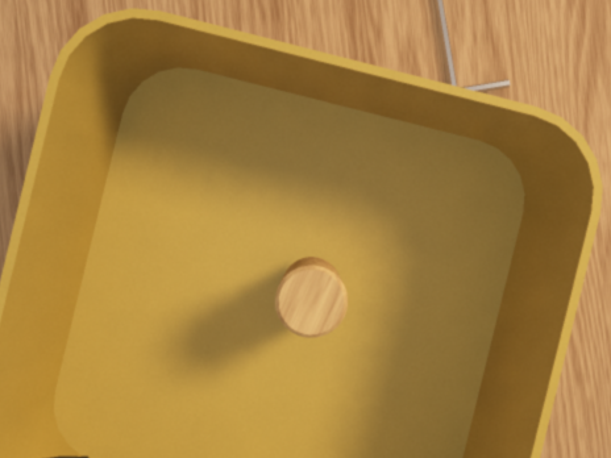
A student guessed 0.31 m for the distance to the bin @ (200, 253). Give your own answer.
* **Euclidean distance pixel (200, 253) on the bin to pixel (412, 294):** 0.1 m
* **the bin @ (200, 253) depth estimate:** 0.27 m
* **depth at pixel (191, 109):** 0.27 m
